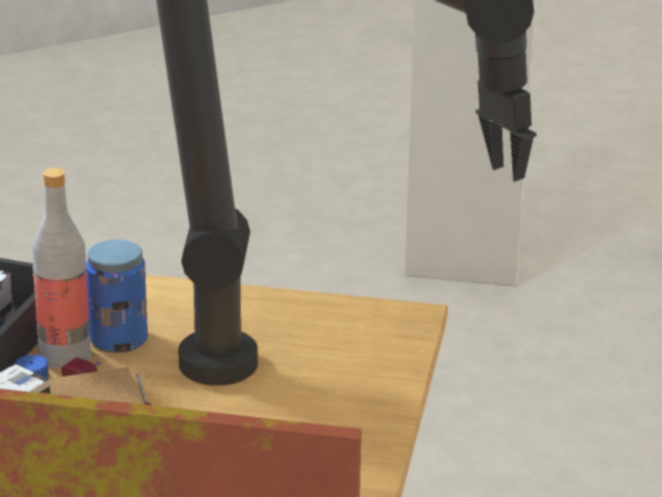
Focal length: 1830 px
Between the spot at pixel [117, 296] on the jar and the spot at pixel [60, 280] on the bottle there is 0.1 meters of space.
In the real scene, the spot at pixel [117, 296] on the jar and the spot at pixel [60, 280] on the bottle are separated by 0.1 meters, point to point.
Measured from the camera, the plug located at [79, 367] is 2.7 meters away.
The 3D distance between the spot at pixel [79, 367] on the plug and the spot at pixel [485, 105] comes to 0.7 meters.
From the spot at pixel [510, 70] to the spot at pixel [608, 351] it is 1.9 meters.
